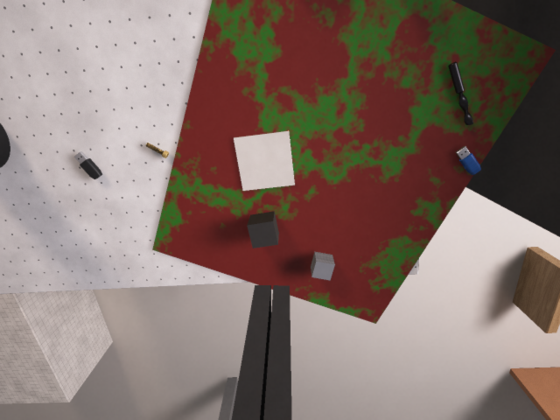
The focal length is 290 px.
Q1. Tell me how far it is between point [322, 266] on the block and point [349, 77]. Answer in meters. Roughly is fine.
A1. 0.24

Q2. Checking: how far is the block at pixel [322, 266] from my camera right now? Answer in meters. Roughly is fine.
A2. 0.4

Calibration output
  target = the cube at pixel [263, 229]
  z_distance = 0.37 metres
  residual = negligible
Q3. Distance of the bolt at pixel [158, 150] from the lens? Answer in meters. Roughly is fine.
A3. 0.37

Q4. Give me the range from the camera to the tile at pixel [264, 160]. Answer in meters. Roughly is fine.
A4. 0.37

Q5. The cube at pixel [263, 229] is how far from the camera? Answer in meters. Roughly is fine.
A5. 0.37

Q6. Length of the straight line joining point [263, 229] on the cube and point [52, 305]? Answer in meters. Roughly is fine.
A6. 1.34

